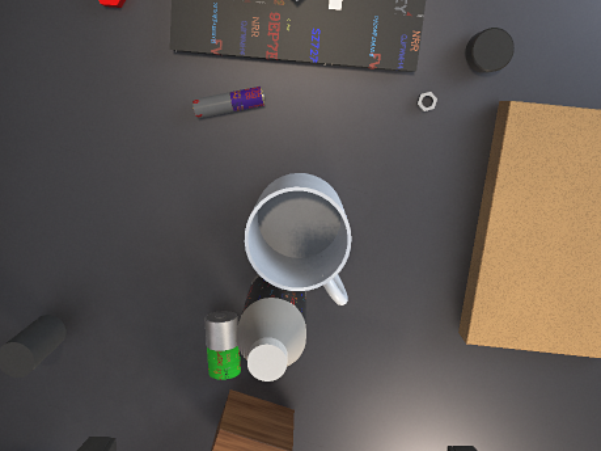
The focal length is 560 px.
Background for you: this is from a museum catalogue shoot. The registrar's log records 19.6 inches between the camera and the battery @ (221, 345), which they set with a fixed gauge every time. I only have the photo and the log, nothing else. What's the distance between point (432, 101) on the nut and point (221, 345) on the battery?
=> 10.9 inches
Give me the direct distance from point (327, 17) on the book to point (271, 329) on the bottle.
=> 9.9 inches
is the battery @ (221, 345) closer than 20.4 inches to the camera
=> yes
